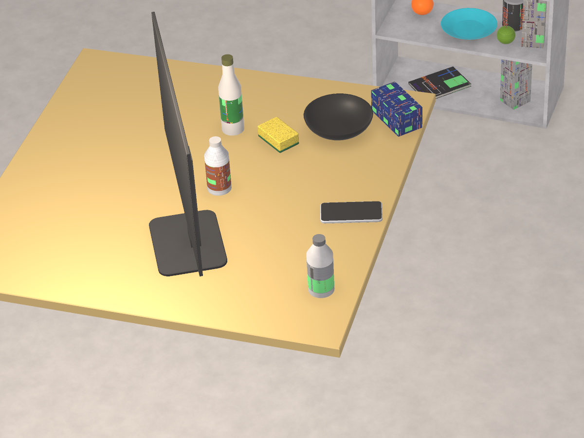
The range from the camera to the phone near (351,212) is 4.51 metres.
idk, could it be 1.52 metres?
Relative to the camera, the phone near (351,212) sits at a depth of 4.51 metres.
